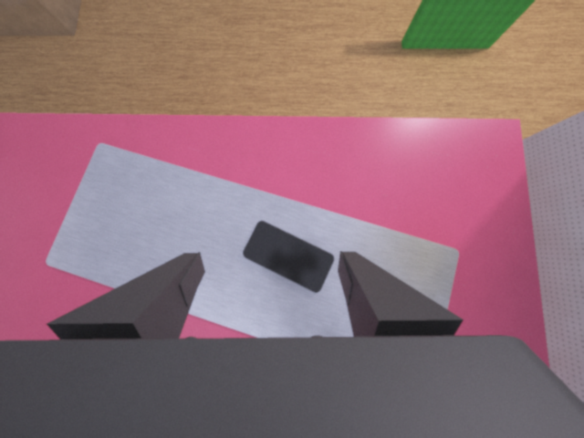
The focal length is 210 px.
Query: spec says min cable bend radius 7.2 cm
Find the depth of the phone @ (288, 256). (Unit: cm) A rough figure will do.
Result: approx. 35 cm
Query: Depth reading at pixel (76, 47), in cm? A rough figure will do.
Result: approx. 146 cm
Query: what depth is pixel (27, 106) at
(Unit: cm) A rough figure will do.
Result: approx. 141 cm
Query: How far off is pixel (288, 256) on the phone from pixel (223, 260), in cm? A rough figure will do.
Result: approx. 11 cm
